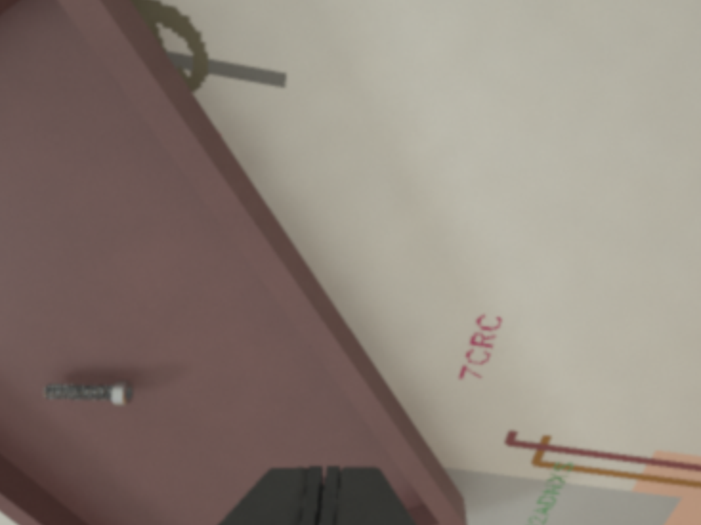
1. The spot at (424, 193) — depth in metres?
0.15 meters
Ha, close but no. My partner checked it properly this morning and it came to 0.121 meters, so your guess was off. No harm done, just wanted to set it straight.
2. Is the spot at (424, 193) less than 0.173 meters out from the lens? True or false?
True
